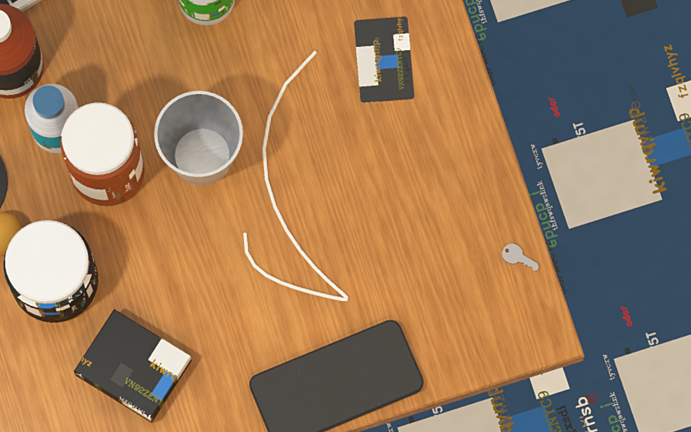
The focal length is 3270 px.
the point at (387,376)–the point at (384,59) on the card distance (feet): 1.1
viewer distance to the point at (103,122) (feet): 10.2
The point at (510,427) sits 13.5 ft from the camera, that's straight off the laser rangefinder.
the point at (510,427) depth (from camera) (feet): 13.5
